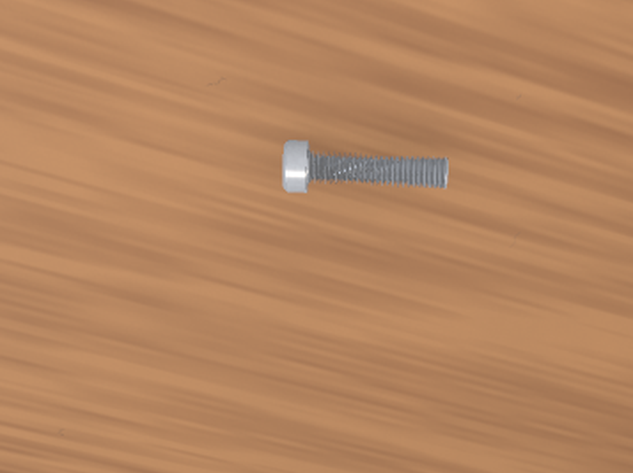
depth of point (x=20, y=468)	0.276 m
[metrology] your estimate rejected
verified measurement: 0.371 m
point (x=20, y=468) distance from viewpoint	0.371 m
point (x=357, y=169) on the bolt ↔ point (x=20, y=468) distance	0.189 m
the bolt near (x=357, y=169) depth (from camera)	0.294 m
